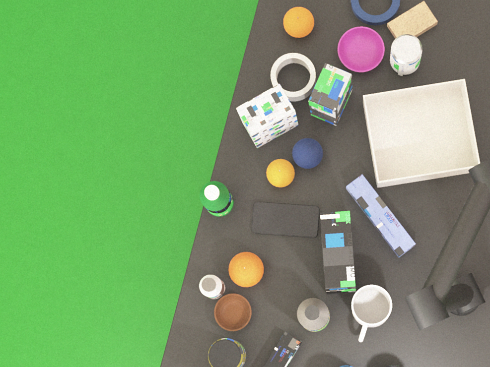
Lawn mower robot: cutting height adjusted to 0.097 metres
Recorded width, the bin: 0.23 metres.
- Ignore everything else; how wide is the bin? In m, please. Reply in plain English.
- From what you told me, 0.23 metres.
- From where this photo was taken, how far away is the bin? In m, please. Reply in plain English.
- The depth is 2.95 metres.
